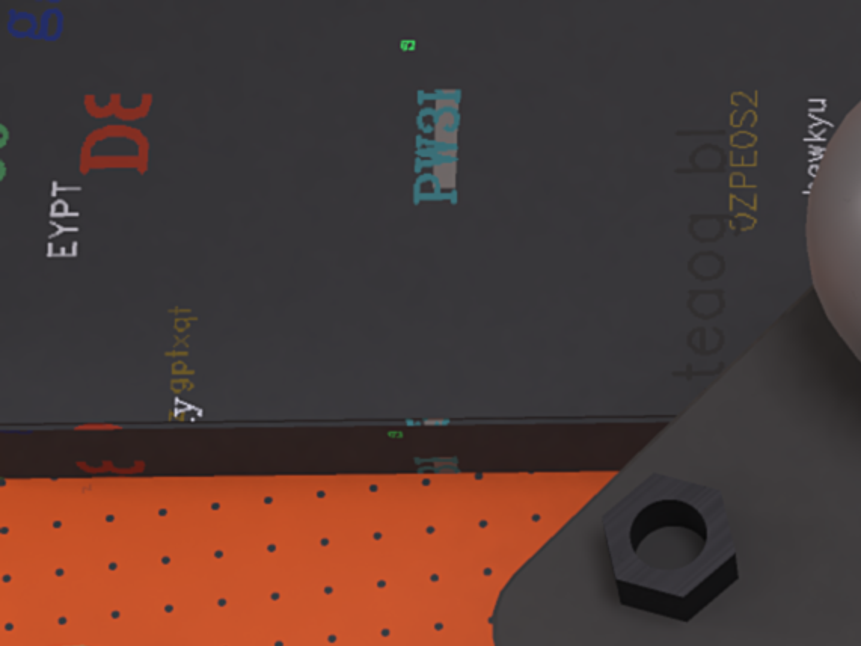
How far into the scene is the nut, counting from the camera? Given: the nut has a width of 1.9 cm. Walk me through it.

Actual size = 1.9 cm (given)
Edges: (610, 560), (731, 533)
Size in the image = √((731 − 610)² + (560 − 533)²) = 124 px
Focal length ≈ 4920 px
Distance = focal length × actual size / size in the image = 4920 × 1.9 / 124 = 75.4 cm
